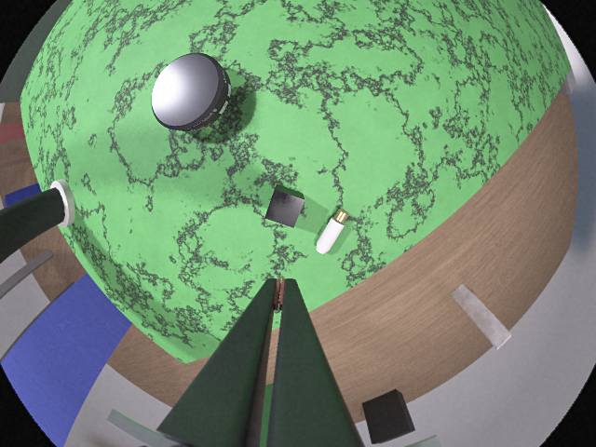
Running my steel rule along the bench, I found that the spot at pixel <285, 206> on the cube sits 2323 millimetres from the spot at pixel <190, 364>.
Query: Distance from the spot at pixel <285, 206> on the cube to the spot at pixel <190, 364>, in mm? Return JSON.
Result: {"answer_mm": 2323}
